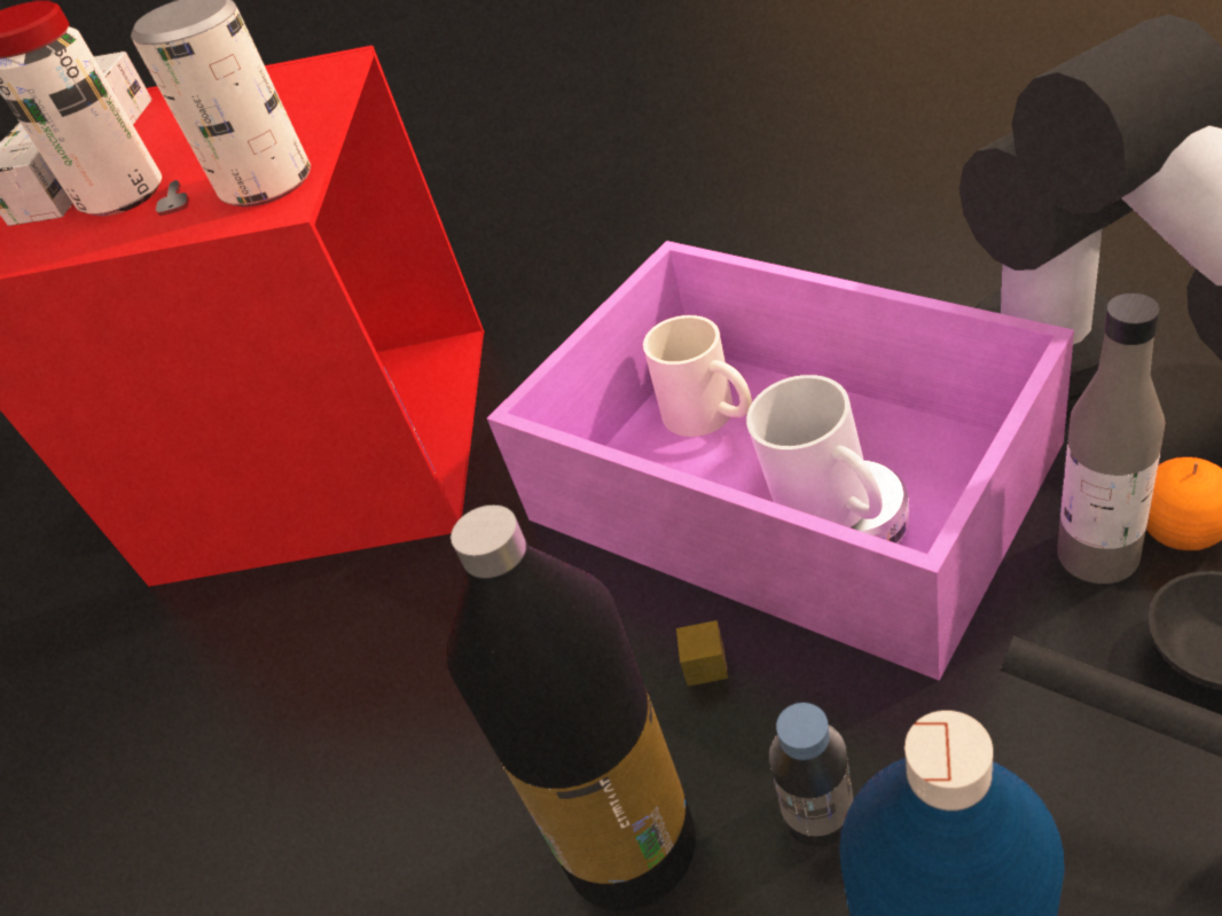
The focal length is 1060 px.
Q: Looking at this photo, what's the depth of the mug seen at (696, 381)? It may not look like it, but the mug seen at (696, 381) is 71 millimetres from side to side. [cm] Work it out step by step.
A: Physical size ≈ 7.1 cm (as stated)
Edge pixels: (656, 392), (724, 358)
Size in the image = sqrt((724 - 656)^2 + (392 - 358)^2) = 76 px
Distance = focal length * physical size / size in the image = 1060 * 7.1 / 76 = 99.0 cm
